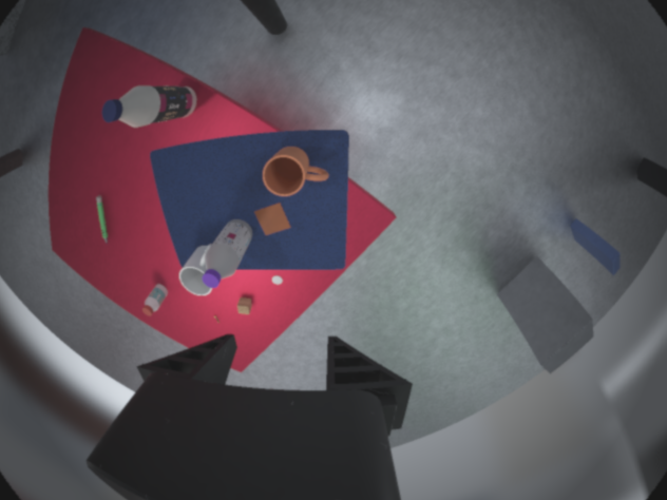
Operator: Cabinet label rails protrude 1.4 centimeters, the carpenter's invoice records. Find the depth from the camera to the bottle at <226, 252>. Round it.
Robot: The depth is 40 centimeters.
